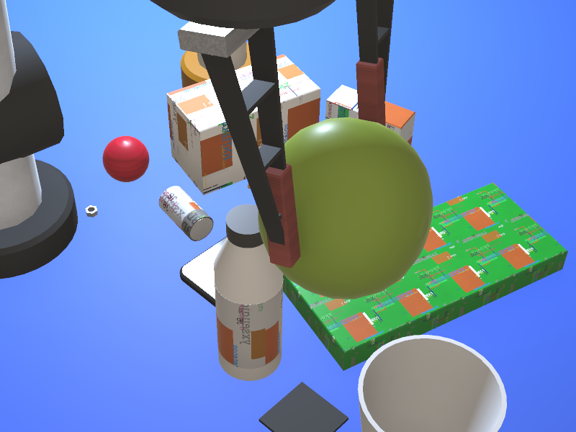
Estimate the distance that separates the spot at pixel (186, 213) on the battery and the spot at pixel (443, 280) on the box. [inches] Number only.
9
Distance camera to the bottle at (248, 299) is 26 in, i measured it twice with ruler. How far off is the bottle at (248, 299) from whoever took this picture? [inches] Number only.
26
